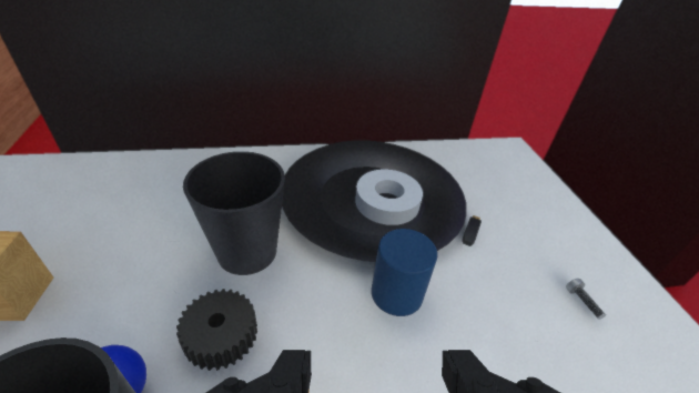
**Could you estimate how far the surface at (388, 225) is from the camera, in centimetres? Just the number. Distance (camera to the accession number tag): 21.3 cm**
38.8

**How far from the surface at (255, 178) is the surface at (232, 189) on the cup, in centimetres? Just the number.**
2.4

